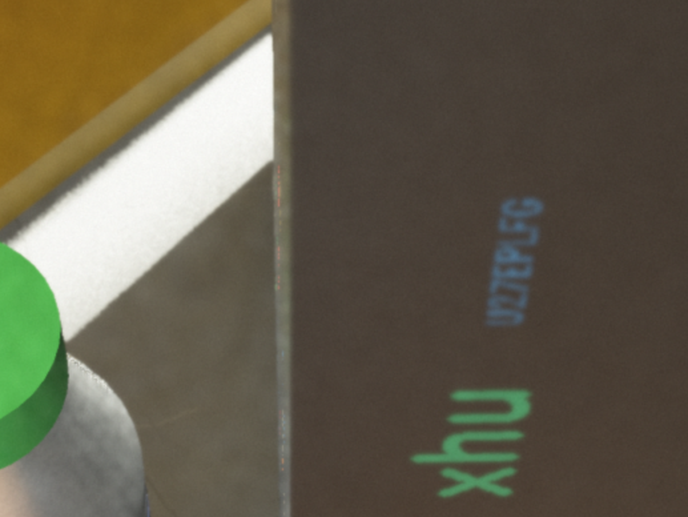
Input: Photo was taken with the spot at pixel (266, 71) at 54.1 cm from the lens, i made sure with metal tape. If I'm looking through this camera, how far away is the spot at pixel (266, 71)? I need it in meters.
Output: 0.541 meters
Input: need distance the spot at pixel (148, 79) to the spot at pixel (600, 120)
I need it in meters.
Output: 0.369 meters
